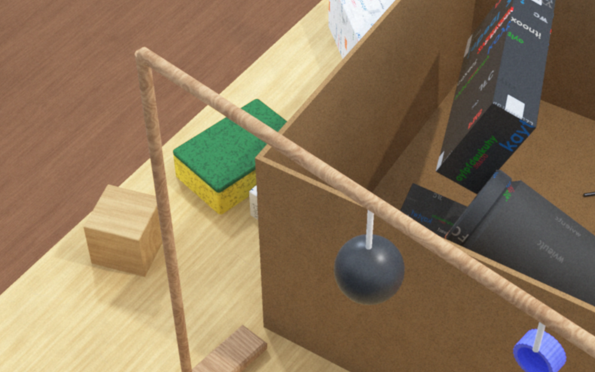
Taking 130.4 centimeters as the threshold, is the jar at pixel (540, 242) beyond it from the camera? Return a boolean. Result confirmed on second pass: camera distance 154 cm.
true

